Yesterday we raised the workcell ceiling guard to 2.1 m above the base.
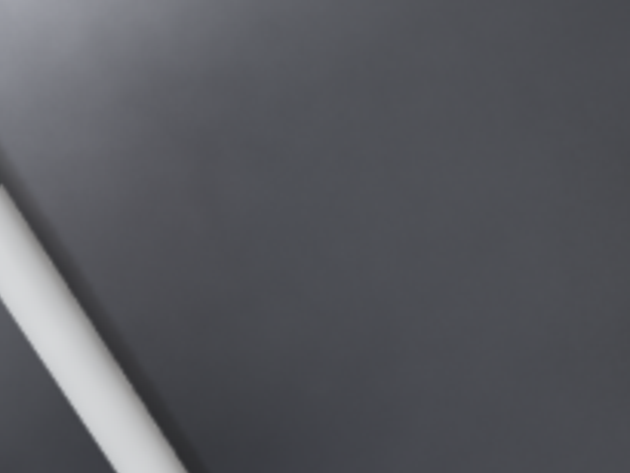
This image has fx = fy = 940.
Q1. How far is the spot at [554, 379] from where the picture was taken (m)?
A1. Roughly 0.154 m from the viewpoint.

